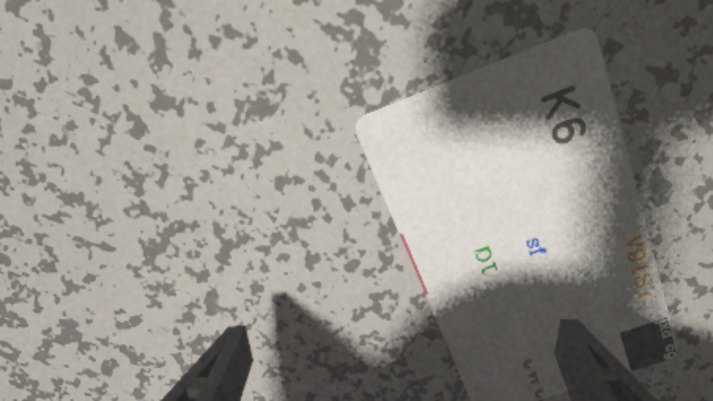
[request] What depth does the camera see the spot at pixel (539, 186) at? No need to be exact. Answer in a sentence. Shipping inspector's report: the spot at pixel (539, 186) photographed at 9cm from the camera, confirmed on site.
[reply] The camera sees the spot at pixel (539, 186) at a depth of 9cm.
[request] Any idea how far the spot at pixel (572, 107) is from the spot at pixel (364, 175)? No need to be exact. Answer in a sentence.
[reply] Measured in 3D, the distance from the spot at pixel (572, 107) to the spot at pixel (364, 175) is 4cm.
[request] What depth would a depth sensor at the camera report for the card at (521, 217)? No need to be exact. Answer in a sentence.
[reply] Along the camera's viewing axis, the card at (521, 217) is 9cm out.
